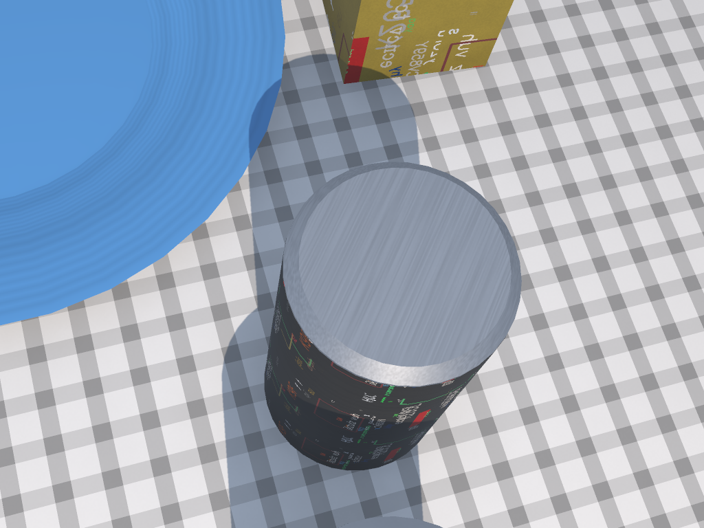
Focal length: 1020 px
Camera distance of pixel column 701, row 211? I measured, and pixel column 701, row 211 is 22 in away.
22 in.

